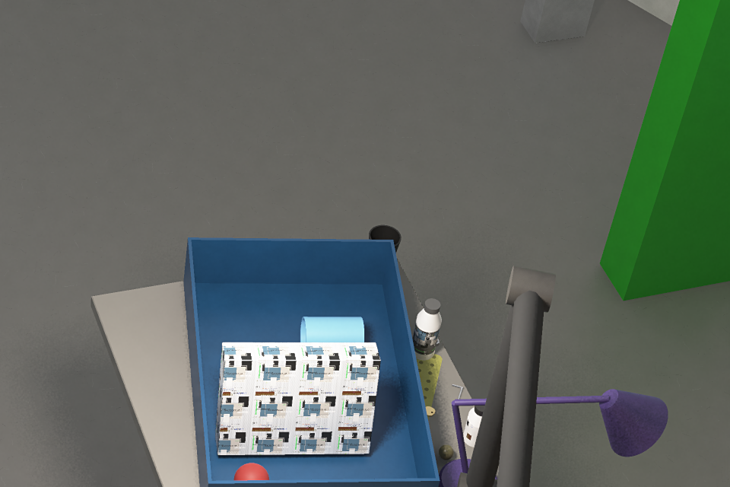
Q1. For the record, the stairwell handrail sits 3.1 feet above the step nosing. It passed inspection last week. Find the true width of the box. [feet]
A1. Probably around 0.9 feet.

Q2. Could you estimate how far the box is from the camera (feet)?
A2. That's 11.1 feet.

